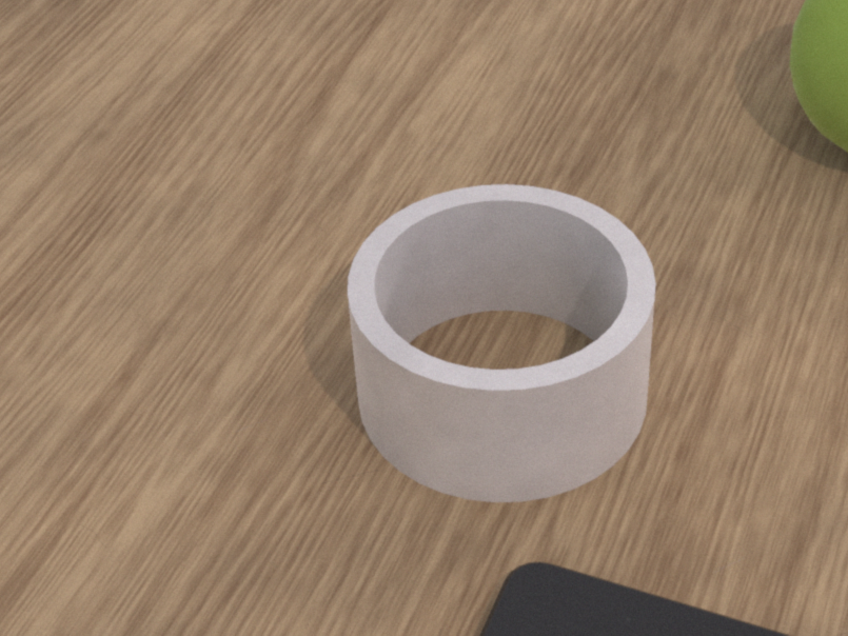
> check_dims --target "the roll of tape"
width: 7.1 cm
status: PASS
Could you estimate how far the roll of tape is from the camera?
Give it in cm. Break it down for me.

Physical span: about 7.1 cm (as stated)
Endpoints: (353, 343), (650, 343)
Apparent span = 650 - 353 = 297 px
Focal length: about 1560 px
Depth = focal length * physical span / apparent span = 1560 * 7.1 / 297 = 37.3 cm
